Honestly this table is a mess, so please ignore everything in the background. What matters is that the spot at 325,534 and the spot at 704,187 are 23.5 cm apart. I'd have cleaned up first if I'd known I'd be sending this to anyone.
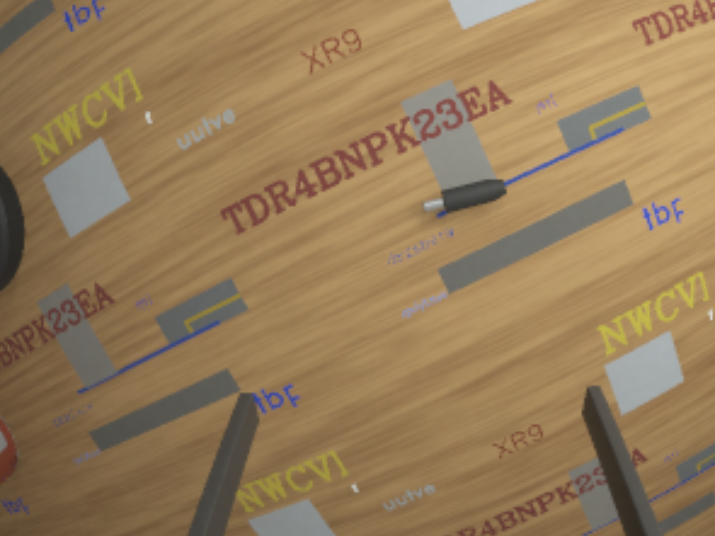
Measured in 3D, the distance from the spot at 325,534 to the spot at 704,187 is 23.5 cm.
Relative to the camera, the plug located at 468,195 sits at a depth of 19.7 cm.
